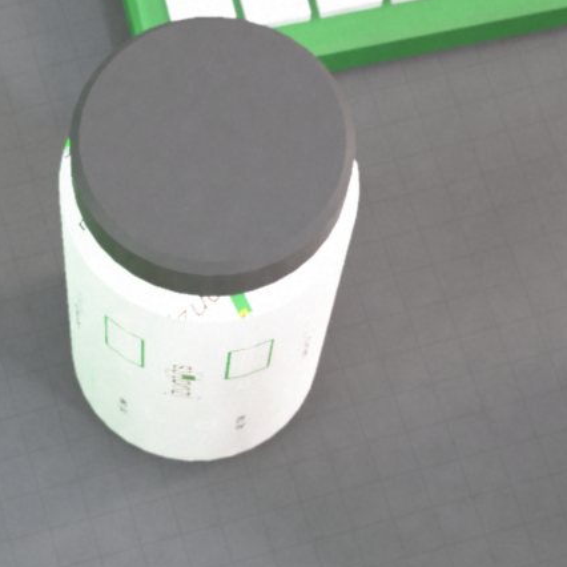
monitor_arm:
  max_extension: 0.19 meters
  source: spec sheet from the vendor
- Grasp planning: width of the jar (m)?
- 0.057 meters or so.
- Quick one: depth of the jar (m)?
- Somewhere near 0.379 meters.
